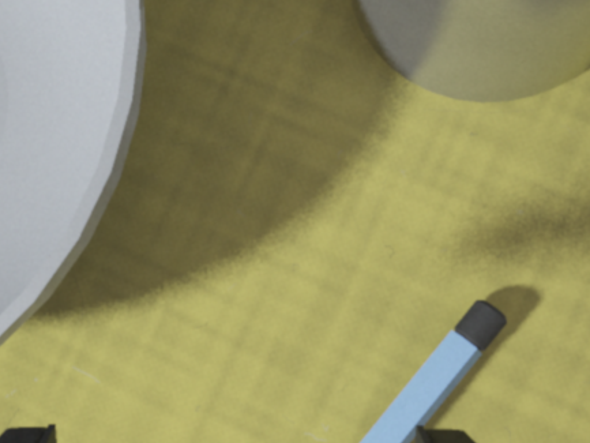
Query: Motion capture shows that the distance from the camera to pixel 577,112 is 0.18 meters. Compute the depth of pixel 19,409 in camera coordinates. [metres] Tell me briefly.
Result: 0.18 meters.
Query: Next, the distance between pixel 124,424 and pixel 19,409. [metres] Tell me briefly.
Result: I get 0.029 meters.
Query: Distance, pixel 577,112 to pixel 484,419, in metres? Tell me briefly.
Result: I get 0.078 meters.
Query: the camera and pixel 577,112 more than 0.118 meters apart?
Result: Yep.
